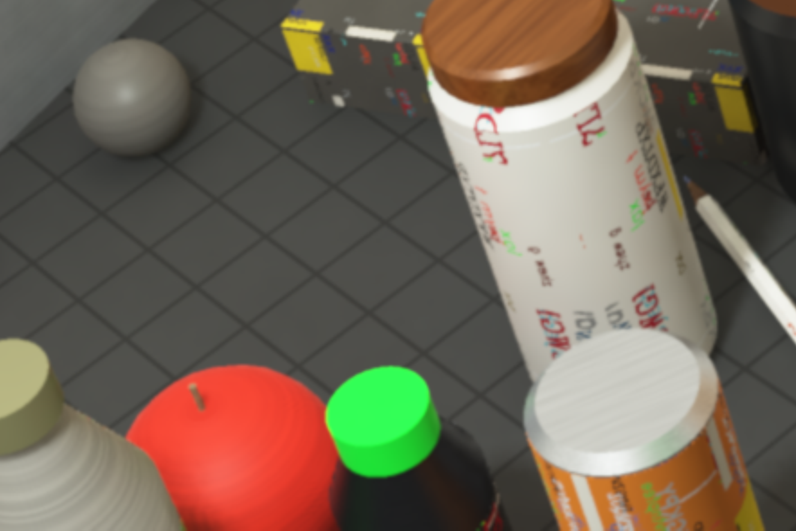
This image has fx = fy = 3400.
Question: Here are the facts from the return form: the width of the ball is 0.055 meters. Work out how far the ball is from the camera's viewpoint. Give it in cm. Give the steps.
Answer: Physical span ≈ 5.5 cm (given)
Edge pixels: (72, 98), (189, 98)
Apparent span = 189 - 72 = 117 px
Distance = focal length · physical span / apparent span = 3400 · 5.5 / 117 = 159.8 cm
